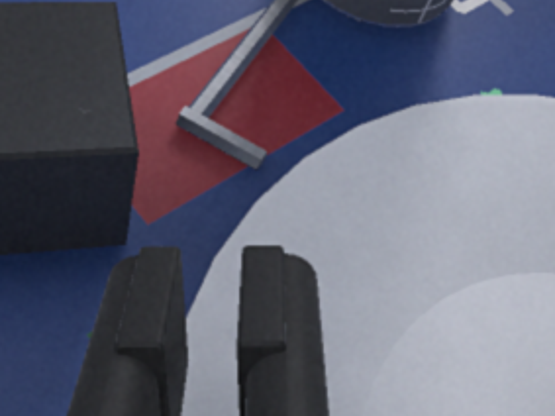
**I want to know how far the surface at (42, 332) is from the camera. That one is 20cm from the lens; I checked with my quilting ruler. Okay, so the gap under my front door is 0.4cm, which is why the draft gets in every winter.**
The camera is 20cm from the surface at (42, 332).

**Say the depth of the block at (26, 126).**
The depth is 17.8cm.

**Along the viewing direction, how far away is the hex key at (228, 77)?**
That's 24.3cm.

